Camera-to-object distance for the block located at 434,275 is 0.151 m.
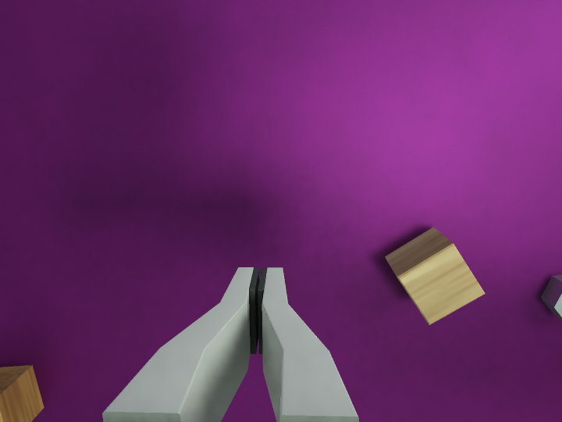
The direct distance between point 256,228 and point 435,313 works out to 0.081 m.
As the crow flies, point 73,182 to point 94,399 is 0.111 m.
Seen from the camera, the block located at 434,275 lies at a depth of 0.151 m.
